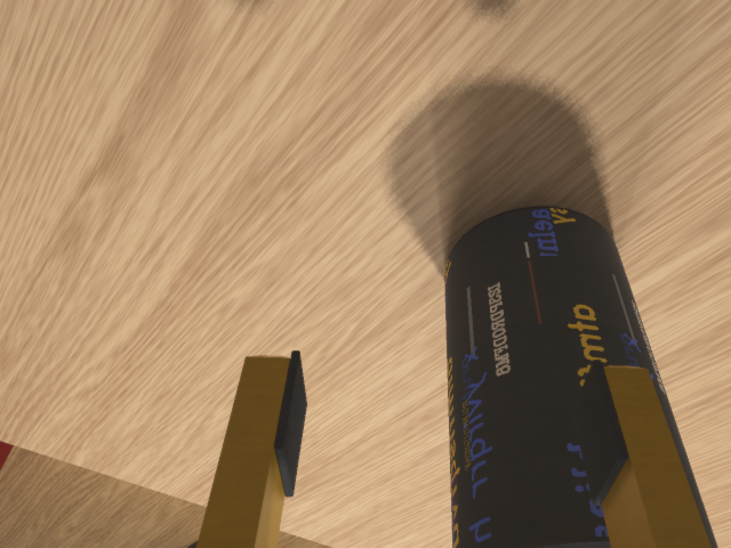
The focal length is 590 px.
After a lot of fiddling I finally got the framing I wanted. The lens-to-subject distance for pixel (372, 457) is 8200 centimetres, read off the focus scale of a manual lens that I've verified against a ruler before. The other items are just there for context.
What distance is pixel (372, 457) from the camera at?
It looks closer to 34.6 centimetres, so I'd double-check that 8200 centimetres.
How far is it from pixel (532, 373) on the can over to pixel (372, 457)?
20.9 centimetres
